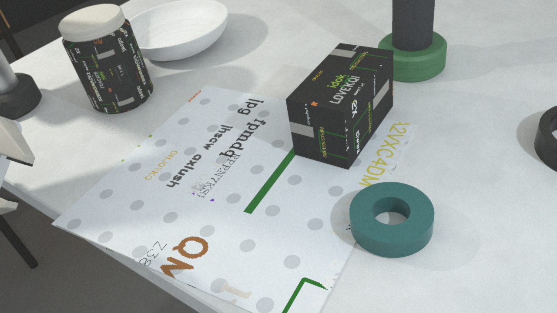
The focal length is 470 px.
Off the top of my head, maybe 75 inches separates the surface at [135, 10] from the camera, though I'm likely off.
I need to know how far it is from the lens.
35.6 inches.
